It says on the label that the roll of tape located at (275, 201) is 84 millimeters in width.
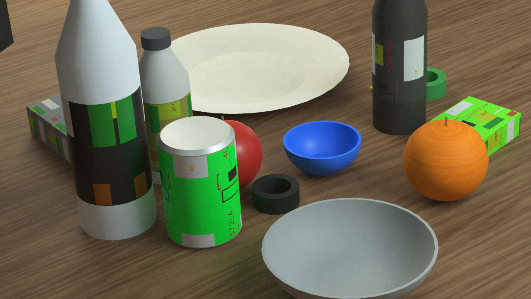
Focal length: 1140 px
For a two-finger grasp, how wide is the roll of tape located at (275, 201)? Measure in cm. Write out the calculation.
Physical size ≈ 8.4 cm, as given
Answer: 8.4 cm
